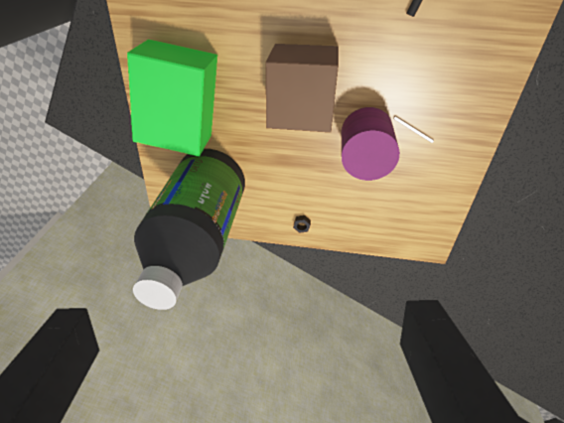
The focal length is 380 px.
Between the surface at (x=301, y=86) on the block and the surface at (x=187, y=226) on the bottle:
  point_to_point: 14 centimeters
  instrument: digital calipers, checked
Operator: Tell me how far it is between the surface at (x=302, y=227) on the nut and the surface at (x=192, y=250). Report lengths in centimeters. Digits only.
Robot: 16.4
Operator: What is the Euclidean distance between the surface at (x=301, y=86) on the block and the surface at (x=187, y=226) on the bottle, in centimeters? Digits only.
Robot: 14
